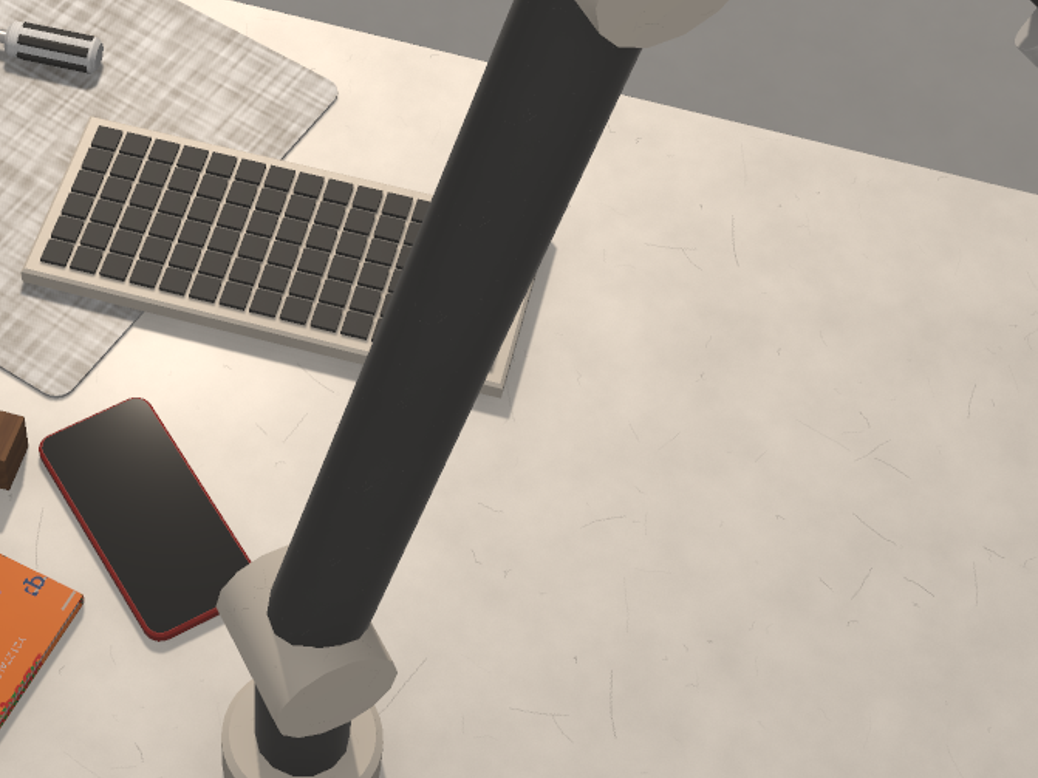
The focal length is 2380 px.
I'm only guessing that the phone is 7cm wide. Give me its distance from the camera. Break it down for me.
Actual size ≈ 7.2 cm
Endpoints: (95, 548), (201, 484)
Size in the image = sqrt((201 - 95)^2 + (548 - 484)^2) = 124 px
Distance from the camera = focal length * actual size / size in the image = 2380 * 7.2 / 124 = 138.2 cm
